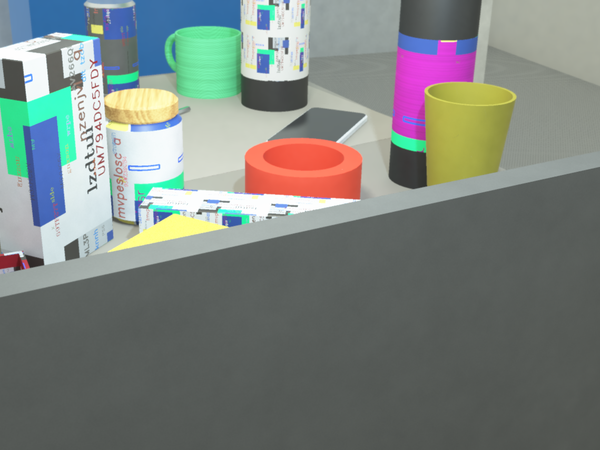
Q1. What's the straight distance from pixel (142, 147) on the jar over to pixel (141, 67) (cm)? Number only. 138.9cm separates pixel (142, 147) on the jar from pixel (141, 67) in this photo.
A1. 138.9

